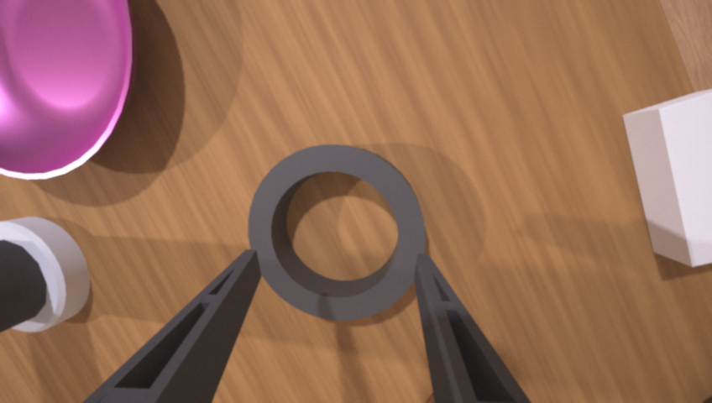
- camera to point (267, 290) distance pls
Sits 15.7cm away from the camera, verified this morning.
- 15.7cm.
